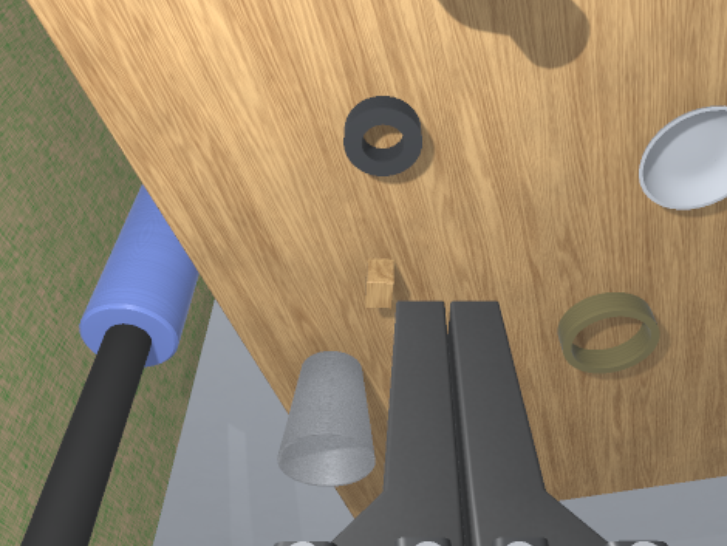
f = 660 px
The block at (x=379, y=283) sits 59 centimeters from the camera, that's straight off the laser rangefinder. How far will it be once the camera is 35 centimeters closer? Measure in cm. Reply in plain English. That would be 24 centimeters.
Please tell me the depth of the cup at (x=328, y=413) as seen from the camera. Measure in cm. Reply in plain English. It's 63.3 centimeters away.
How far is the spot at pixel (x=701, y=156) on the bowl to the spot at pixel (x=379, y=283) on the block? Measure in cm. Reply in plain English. Straight line: 29 centimeters.
